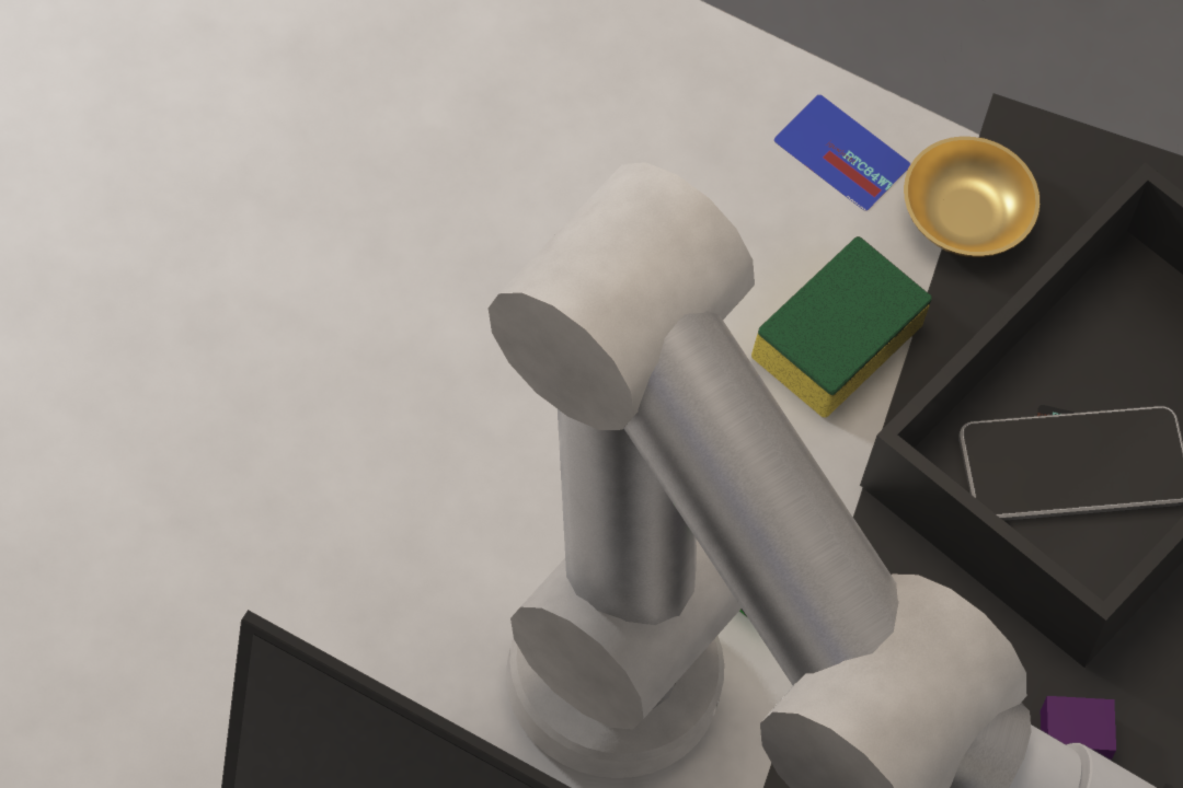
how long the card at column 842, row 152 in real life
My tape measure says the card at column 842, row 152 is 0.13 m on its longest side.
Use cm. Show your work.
Real size = 13.0 cm, as given
Answer: 13.0 cm
